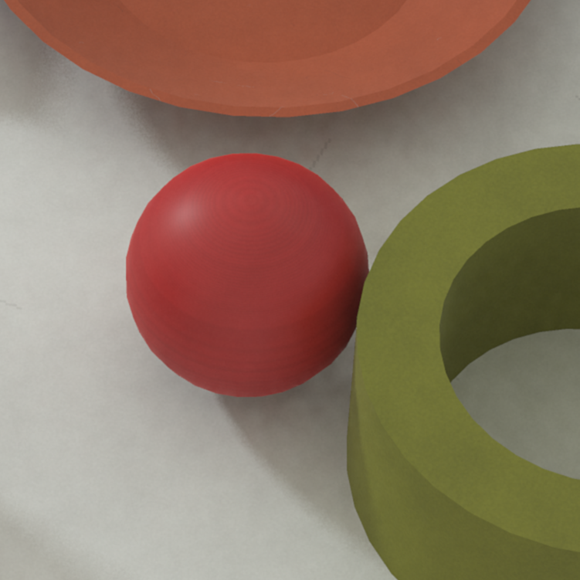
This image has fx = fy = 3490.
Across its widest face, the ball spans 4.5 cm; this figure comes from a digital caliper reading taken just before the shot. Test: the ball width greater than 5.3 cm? No.
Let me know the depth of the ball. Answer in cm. 64.6
